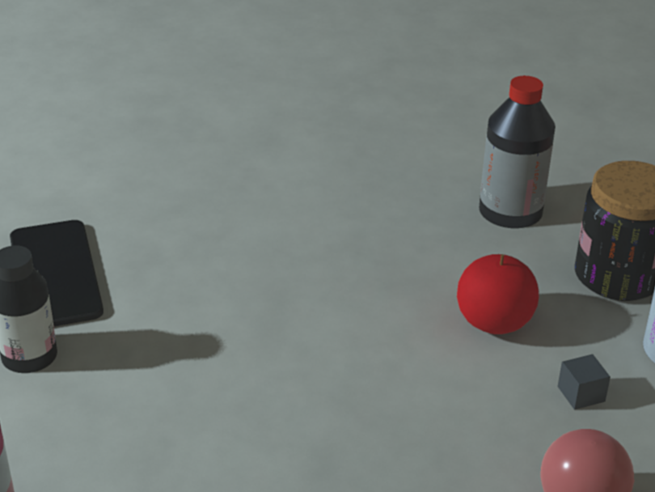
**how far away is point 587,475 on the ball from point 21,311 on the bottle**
45.5 centimeters

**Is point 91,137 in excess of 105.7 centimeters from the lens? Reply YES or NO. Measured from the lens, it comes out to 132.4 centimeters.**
YES

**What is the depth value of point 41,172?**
127 centimeters

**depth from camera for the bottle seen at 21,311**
99.8 centimeters

